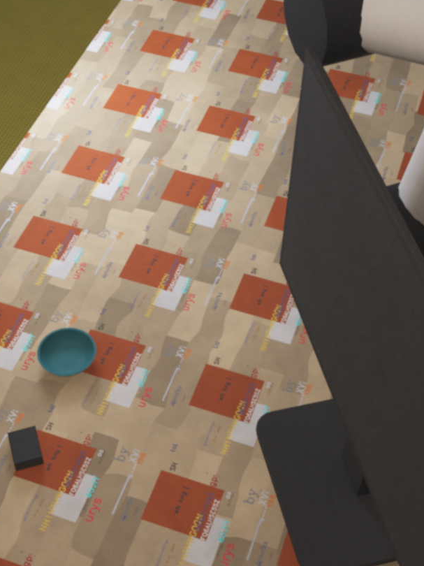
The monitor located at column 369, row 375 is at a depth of 37.1 inches.
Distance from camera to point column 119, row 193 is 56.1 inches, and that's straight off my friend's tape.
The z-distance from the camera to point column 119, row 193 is 56.1 inches.
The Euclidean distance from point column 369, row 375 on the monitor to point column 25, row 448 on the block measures 17.3 inches.
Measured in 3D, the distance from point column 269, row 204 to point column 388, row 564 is 22.8 inches.
